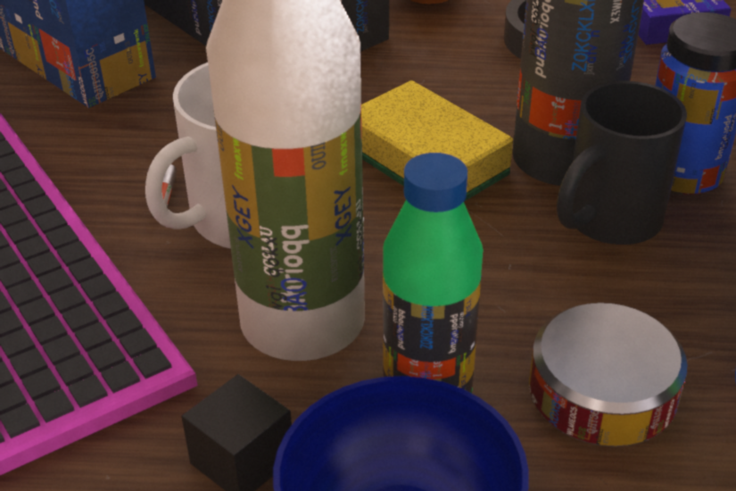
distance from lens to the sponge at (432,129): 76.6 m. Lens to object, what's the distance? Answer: It looks closer to 76.6 cm, so I'd double-check that 76.6 m.
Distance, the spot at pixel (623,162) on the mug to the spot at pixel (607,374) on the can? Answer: Approx. 15.8 cm.
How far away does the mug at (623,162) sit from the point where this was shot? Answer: Approx. 68.4 cm.
